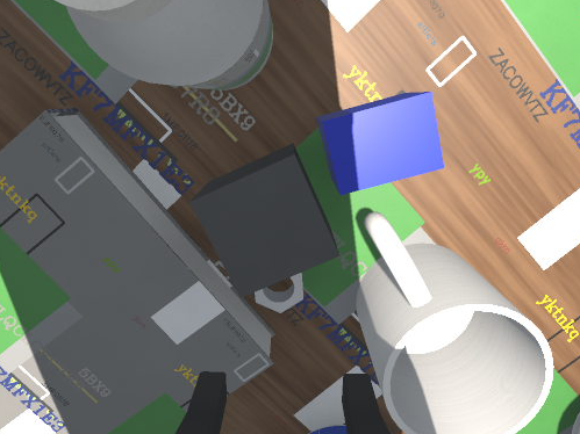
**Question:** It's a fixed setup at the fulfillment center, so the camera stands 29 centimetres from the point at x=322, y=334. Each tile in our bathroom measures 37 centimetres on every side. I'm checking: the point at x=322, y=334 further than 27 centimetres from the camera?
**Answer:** Yes.

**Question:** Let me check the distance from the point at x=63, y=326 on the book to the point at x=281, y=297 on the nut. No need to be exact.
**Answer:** 12 centimetres.

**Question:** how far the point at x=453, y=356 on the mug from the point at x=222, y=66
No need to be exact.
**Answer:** 22 centimetres.

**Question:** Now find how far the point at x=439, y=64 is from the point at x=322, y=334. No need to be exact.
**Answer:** 17 centimetres.

